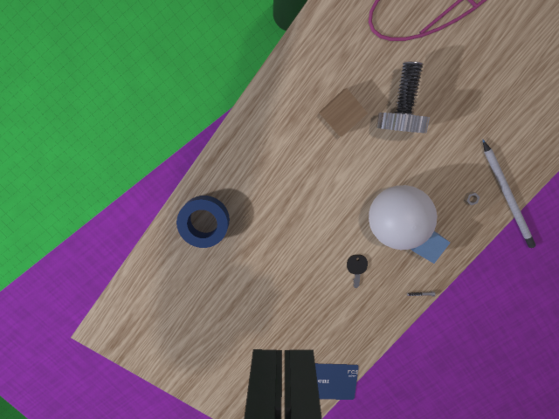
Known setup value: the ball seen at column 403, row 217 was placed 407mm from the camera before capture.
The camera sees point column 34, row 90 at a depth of 1138mm.
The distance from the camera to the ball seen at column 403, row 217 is 407mm.
